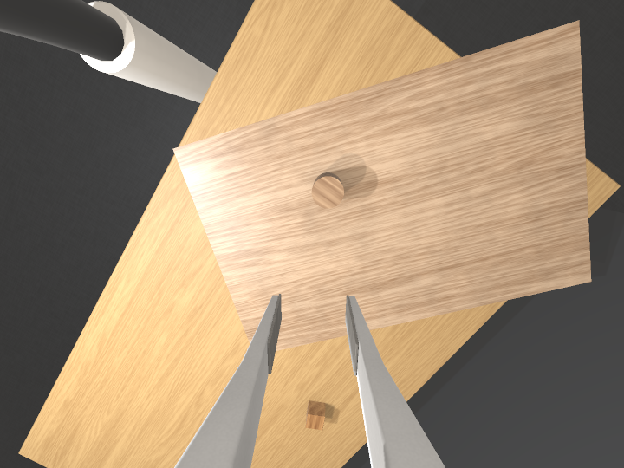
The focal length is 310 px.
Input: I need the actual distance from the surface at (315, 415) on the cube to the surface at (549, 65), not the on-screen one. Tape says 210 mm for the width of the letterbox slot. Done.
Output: Straight line: 693 mm.
